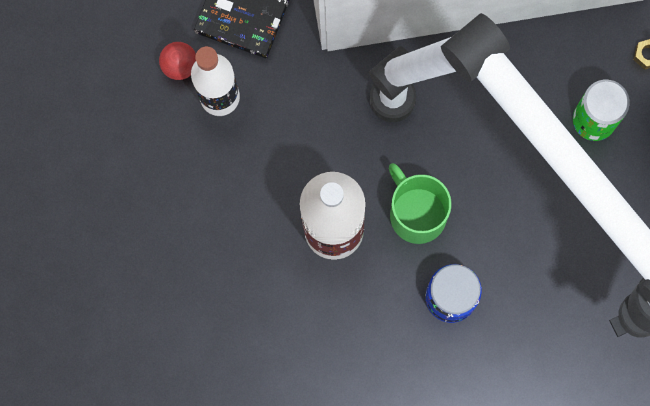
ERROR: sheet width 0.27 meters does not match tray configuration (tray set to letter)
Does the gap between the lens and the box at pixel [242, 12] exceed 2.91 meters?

nope

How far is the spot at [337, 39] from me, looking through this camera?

roughly 2.42 meters

